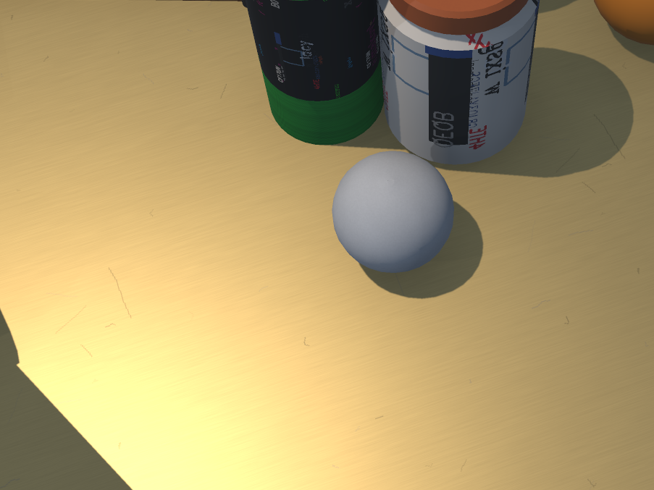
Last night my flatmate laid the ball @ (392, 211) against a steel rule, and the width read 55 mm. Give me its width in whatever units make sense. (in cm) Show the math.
Actual size: about 5.5 cm (given)
Answer: 5.5 cm
